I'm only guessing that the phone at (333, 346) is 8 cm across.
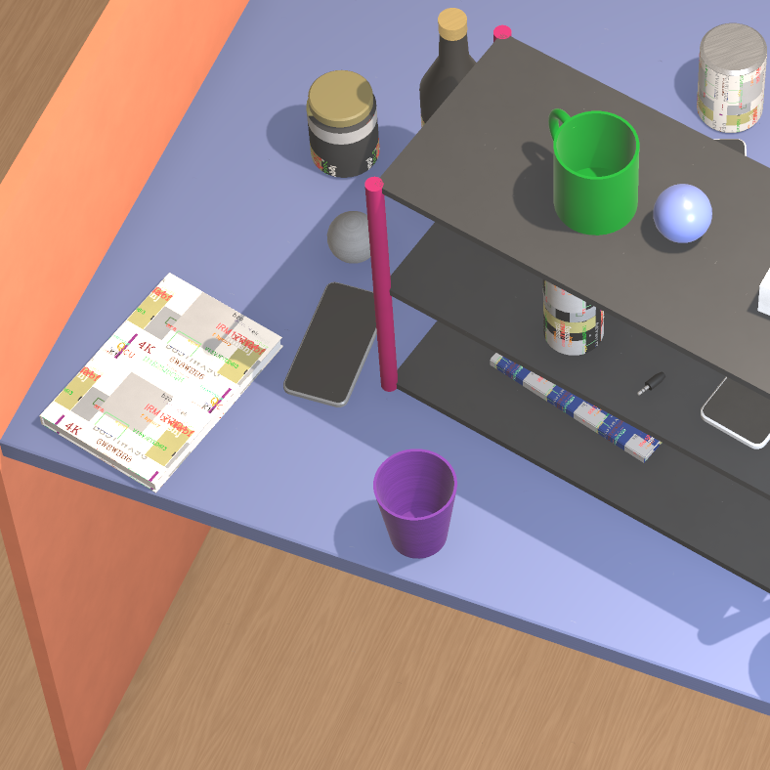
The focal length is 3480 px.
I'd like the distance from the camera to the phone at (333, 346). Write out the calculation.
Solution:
Actual size ~ 7.2 cm
Opposite edges: (306, 332), (366, 358)
Apparent size = sqrt((366 - 306)**2 + (358 - 332)**2) = 65 px
Distance from the camera = focal length * actual size / apparent size = 3480 * 7.2 / 65 = 385.5 cm
